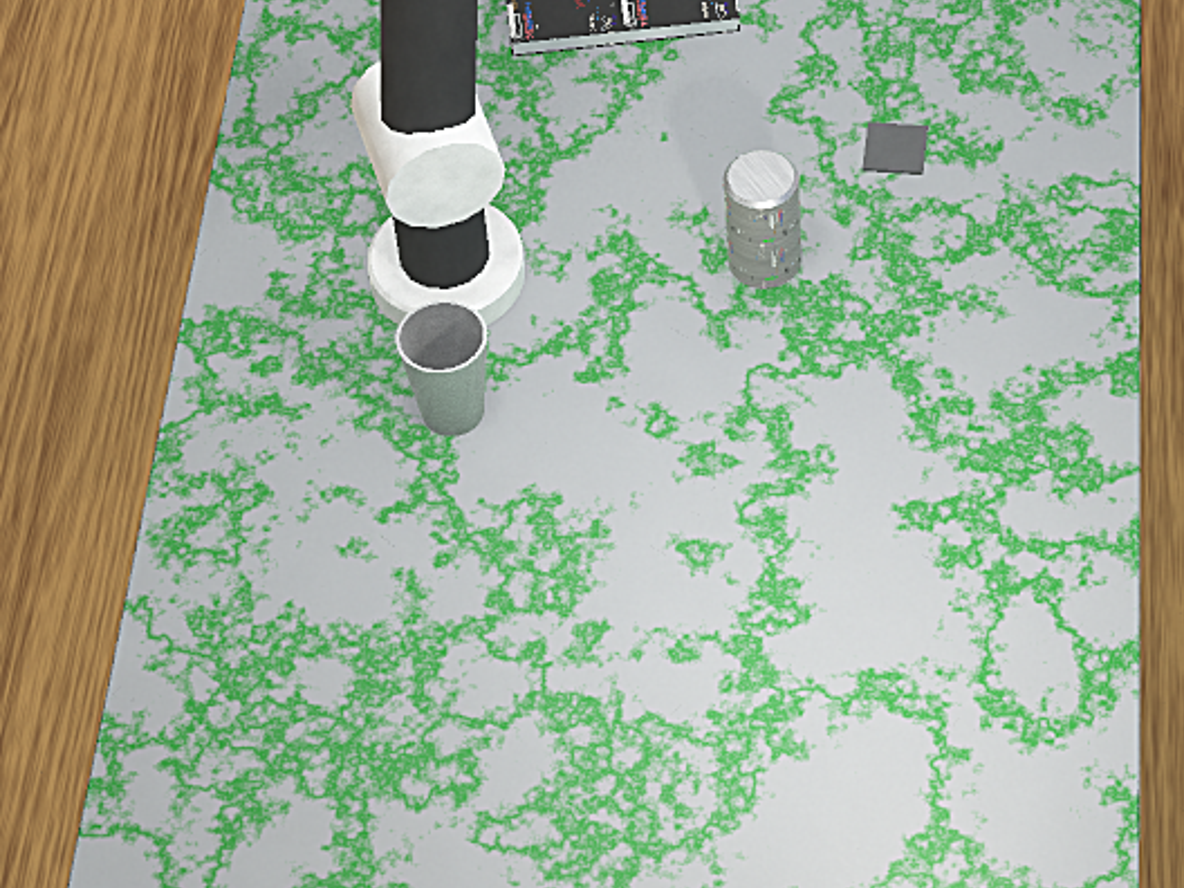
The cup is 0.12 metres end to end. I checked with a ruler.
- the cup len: 0.12 metres
